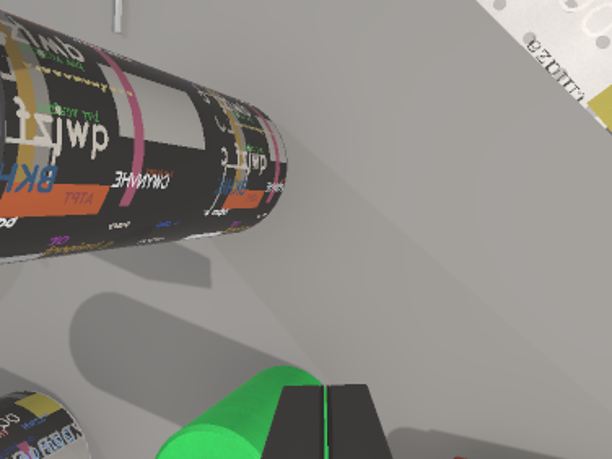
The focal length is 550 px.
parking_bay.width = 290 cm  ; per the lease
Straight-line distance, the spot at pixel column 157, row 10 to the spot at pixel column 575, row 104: 16.8 cm.
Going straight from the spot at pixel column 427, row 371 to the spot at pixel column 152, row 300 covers 11.6 cm.
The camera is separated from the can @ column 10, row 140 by 9.3 cm.
